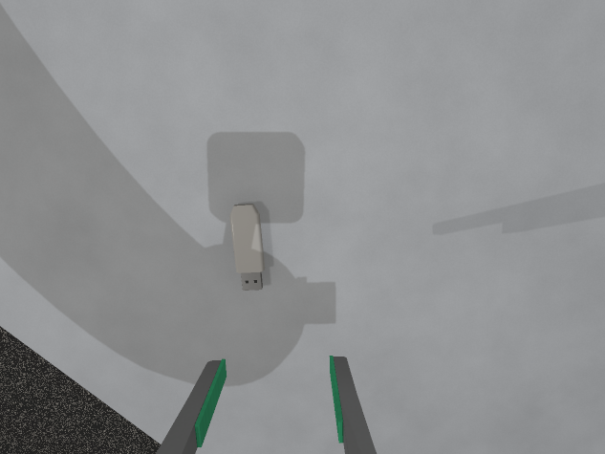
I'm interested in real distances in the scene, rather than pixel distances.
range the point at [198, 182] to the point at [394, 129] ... 11.5 cm
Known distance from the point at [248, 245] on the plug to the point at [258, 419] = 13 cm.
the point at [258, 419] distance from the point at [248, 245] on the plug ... 13 cm
